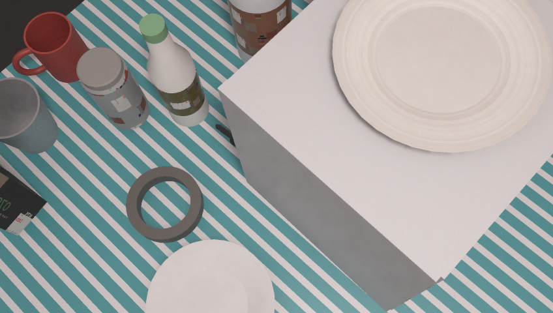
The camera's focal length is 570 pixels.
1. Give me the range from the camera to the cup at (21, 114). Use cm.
85.9 cm
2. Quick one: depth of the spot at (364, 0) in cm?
55.2 cm
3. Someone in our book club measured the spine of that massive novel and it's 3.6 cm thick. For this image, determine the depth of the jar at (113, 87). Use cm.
74.4 cm
